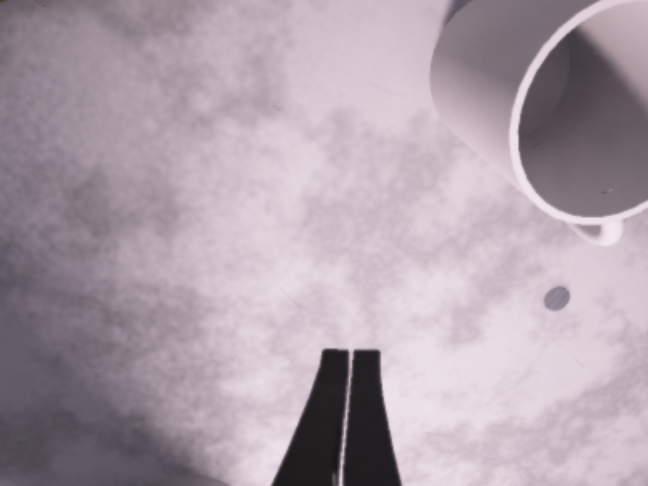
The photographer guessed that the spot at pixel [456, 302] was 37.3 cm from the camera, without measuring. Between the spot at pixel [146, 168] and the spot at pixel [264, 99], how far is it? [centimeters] 7.3
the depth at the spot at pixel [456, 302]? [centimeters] 33.8
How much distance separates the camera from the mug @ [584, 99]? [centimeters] 25.3
